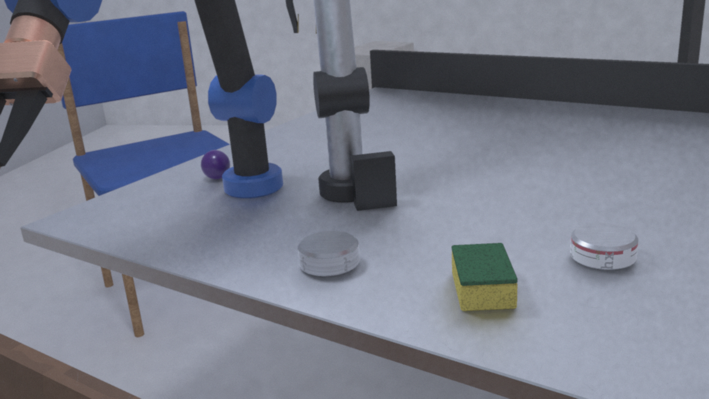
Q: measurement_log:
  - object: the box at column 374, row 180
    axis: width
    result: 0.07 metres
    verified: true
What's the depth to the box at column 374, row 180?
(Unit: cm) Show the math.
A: Actual size = 7.0 cm, as given
Edge pixels: (353, 182), (395, 179)
Size in the image = √((395 - 353)² + (182 - 179)²) = 42 px
Focal length ≈ 700 px
Depth = focal length · actual size / size in the image = 700 · 7.0 / 42 = 116.7 cm
